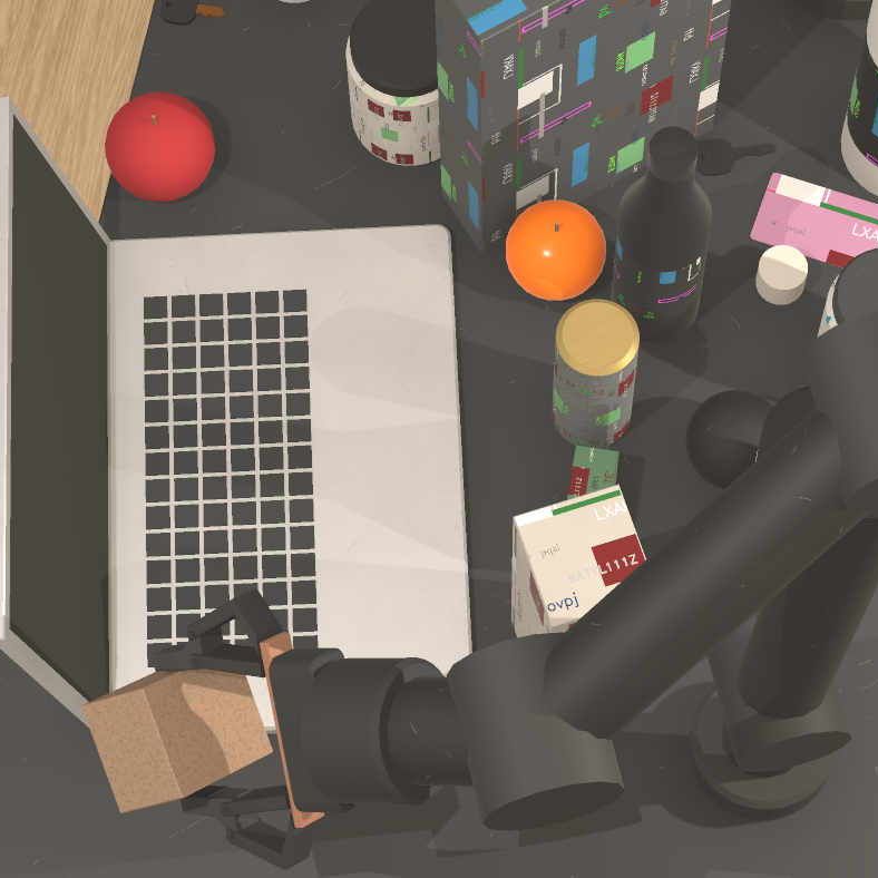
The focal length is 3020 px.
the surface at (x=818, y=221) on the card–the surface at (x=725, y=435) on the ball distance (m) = 0.21
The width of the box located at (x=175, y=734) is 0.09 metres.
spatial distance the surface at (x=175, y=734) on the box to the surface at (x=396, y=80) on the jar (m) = 0.59
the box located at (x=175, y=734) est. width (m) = 0.09
